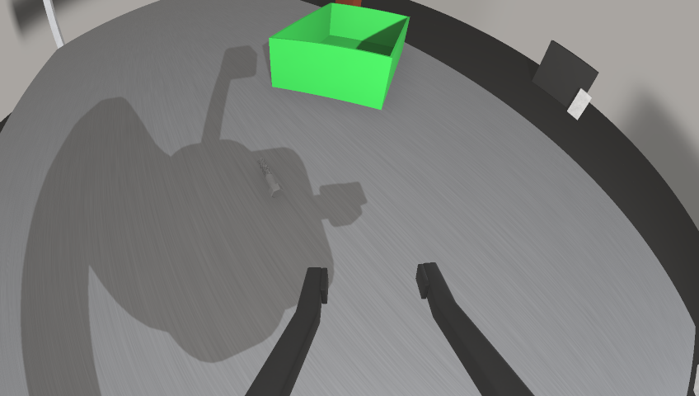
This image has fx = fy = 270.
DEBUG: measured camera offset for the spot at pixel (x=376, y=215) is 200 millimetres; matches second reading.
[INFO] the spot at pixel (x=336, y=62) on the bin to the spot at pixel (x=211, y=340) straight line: 264 millimetres
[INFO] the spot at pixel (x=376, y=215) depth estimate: 200 millimetres
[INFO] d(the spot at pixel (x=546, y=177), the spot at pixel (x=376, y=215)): 219 millimetres
